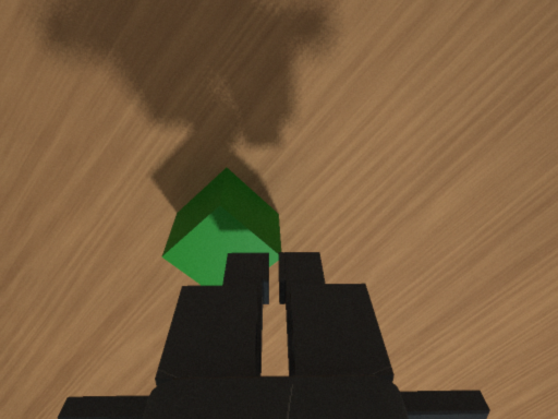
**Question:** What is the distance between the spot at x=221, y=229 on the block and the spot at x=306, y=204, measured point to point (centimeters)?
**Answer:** 5.2 cm.

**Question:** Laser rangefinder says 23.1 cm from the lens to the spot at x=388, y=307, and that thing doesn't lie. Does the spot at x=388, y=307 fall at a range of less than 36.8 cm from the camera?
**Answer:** Yep.

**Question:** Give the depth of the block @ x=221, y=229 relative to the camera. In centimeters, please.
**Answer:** 15.8 cm.

